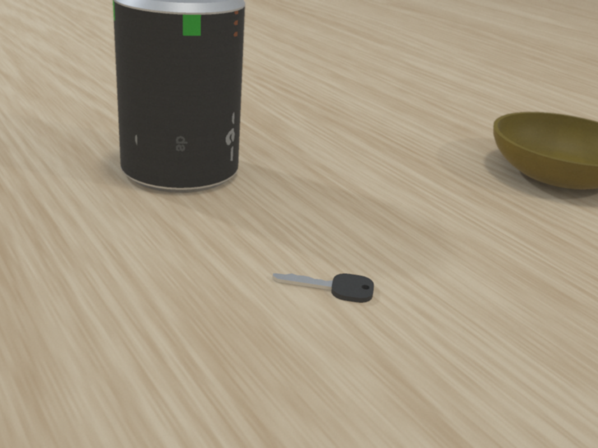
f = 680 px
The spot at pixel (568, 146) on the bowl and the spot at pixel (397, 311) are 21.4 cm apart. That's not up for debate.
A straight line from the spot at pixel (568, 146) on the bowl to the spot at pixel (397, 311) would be 21.4 cm long.
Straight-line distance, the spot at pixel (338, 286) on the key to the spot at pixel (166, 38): 13 cm.
